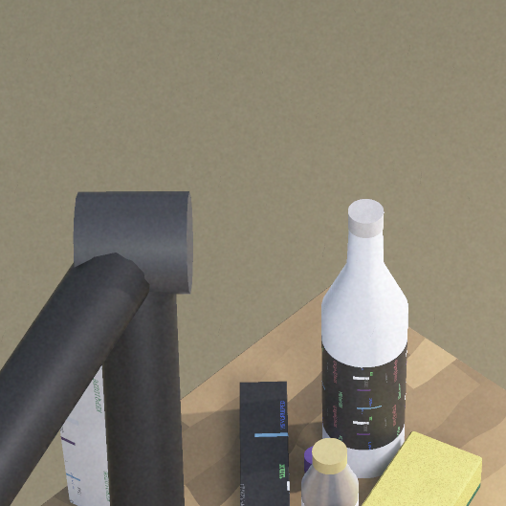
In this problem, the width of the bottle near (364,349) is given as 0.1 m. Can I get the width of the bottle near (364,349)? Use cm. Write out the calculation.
Physical size ≈ 10.0 cm (as stated)
No estimate is needed, so the answer is 10.0 cm.
